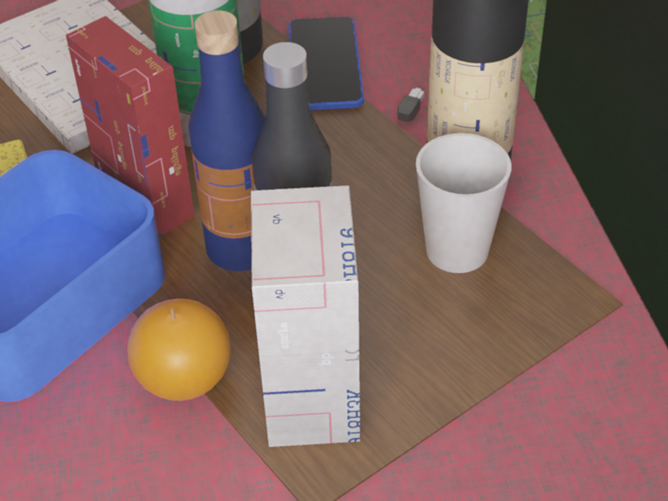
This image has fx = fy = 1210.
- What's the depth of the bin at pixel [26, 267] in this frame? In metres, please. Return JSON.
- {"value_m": 1.023}
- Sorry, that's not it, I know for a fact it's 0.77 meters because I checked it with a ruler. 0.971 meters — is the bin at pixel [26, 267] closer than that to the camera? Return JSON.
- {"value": true}
